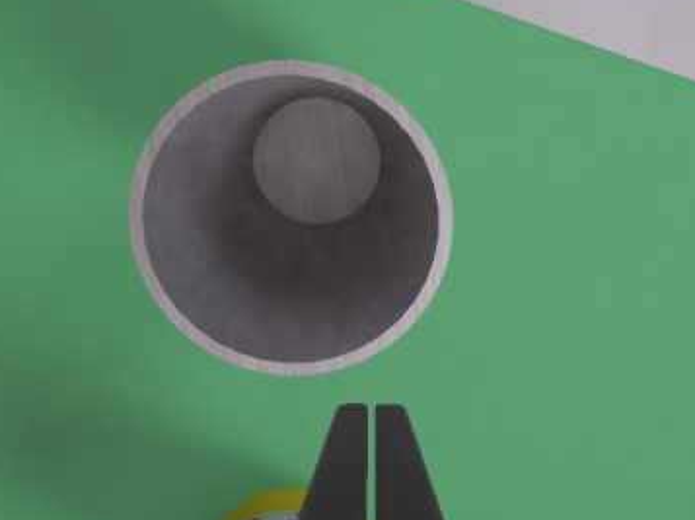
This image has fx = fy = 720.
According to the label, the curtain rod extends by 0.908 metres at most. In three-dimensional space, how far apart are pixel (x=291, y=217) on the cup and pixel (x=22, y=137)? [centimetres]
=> Looks like 9.5 centimetres.
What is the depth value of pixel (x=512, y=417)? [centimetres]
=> 27.3 centimetres from the camera.
